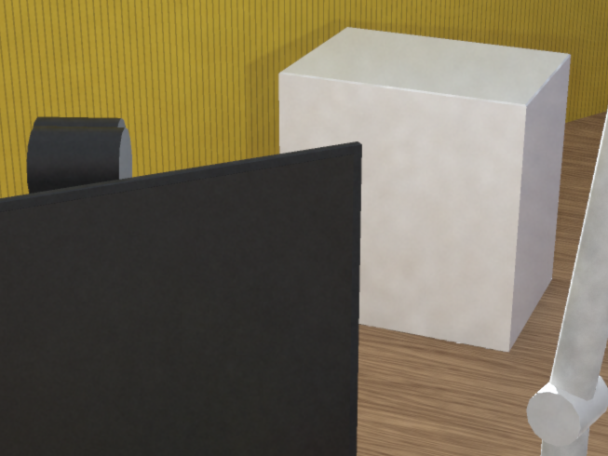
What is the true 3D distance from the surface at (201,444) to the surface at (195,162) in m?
About 2.87 m apart.

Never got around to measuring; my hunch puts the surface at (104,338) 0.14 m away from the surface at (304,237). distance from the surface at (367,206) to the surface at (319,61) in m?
My estimate is 0.39 m.

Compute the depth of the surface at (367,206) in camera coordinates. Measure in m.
Looks like 3.49 m.

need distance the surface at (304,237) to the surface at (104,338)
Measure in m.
Roughly 0.2 m in a straight line.

